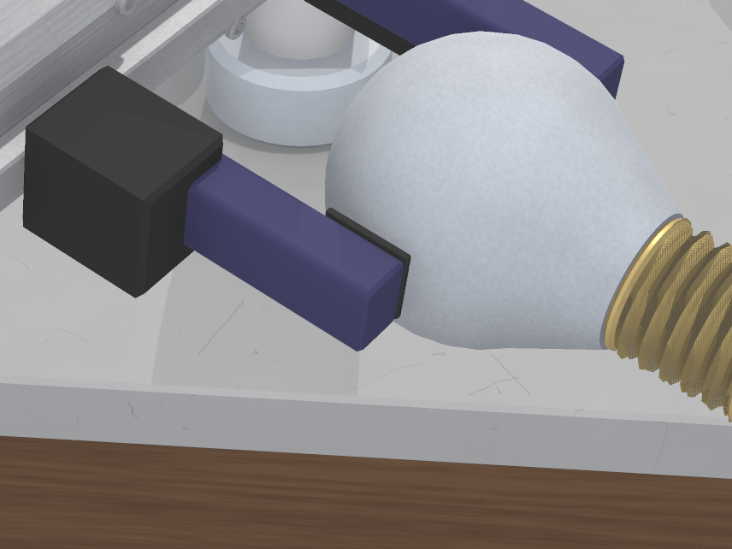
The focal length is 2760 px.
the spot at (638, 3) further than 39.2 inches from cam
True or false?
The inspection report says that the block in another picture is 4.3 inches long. true
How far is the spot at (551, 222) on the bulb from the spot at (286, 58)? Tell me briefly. That's roughly 25.7 inches.
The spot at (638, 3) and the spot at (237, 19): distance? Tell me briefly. It comes to 28 inches.
